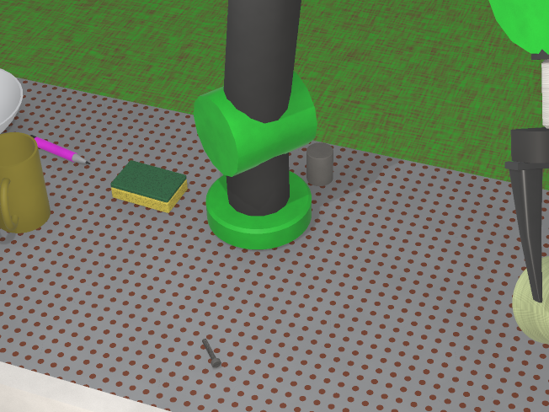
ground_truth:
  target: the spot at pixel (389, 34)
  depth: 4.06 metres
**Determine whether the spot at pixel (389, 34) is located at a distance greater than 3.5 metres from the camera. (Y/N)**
Y

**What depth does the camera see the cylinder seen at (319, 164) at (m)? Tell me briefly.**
The range from the camera to the cylinder seen at (319, 164) is 2.08 metres.

